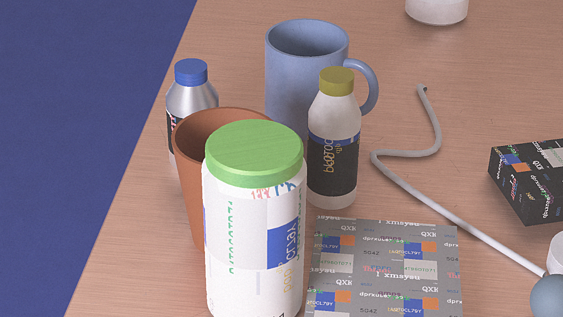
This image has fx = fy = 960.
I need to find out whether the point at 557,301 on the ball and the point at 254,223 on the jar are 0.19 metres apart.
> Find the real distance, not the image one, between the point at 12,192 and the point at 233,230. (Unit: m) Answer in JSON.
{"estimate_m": 1.463}
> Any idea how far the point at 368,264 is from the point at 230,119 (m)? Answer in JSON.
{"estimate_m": 0.169}
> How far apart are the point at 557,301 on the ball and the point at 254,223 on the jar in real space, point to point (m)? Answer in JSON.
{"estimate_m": 0.242}
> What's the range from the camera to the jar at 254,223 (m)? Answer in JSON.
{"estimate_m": 0.676}
